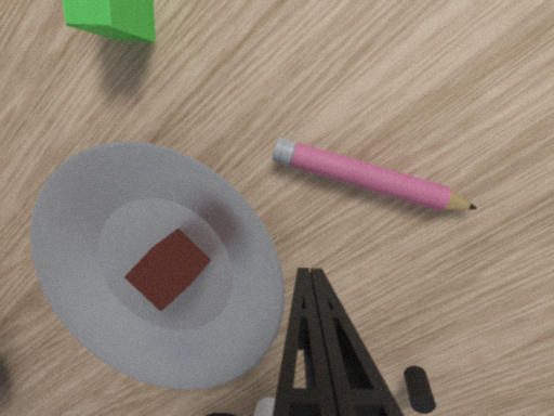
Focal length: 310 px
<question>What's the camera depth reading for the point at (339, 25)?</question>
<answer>7.3 inches</answer>
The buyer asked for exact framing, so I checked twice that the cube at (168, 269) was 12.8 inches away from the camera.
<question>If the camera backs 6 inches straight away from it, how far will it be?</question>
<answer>18.8 inches</answer>
